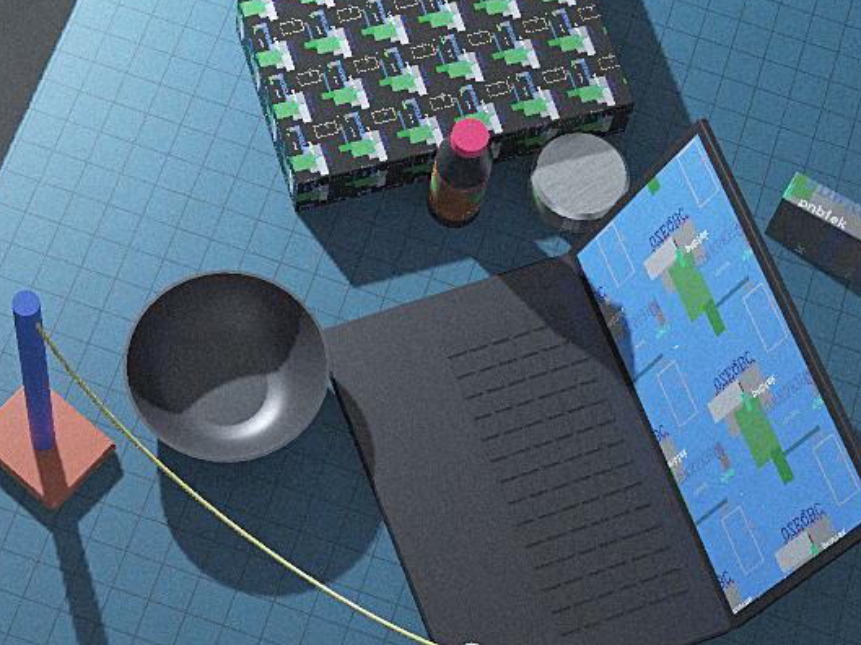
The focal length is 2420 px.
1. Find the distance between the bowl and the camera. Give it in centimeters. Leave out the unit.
199
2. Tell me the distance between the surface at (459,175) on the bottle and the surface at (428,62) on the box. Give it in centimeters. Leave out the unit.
13
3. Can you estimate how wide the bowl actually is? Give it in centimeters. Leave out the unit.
16
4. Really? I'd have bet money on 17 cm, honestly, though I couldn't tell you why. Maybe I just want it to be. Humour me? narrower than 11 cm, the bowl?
No
